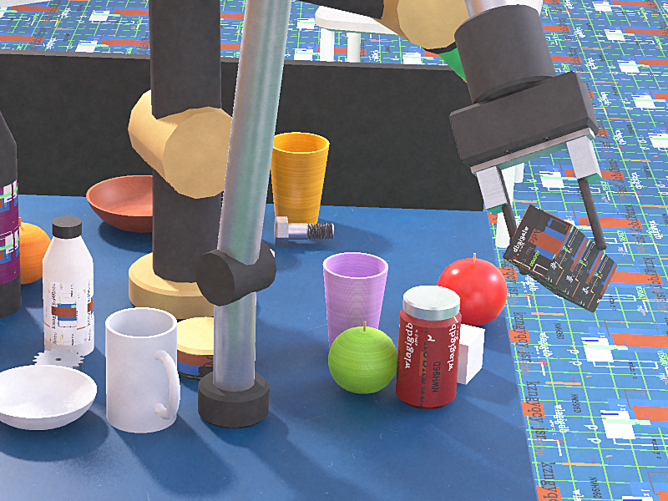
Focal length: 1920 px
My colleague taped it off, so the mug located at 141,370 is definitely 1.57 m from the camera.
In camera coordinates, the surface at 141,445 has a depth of 1.57 m.
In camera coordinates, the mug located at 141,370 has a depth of 1.57 m.
